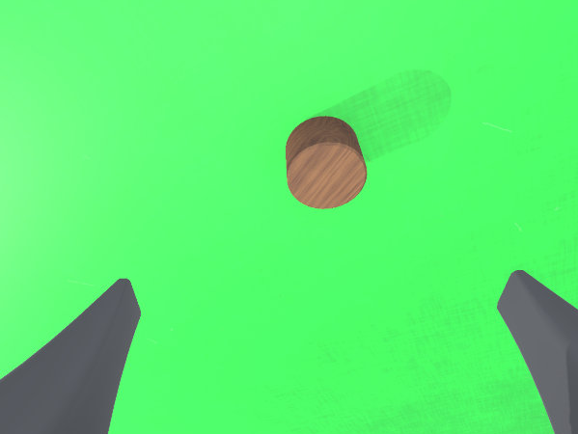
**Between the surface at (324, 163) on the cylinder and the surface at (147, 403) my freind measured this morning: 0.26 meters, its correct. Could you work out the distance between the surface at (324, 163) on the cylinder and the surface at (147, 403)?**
0.26 meters

